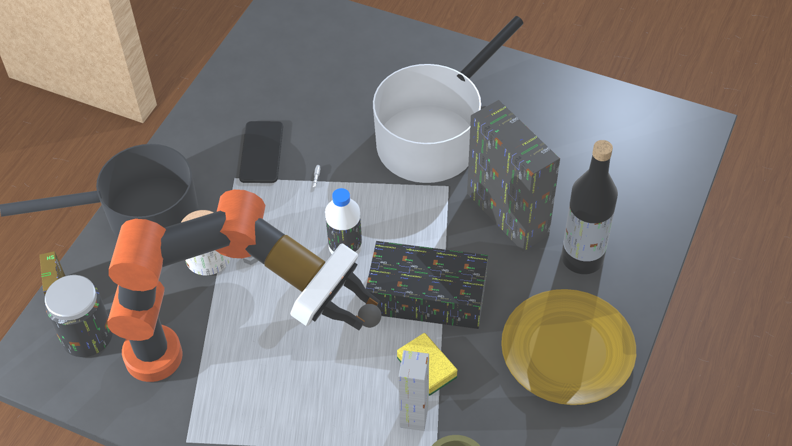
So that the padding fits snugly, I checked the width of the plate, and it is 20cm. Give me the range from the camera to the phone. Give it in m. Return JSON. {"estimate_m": 2.04}
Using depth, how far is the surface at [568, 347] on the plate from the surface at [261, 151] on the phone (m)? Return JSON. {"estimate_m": 0.63}
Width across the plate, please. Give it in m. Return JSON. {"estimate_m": 0.2}
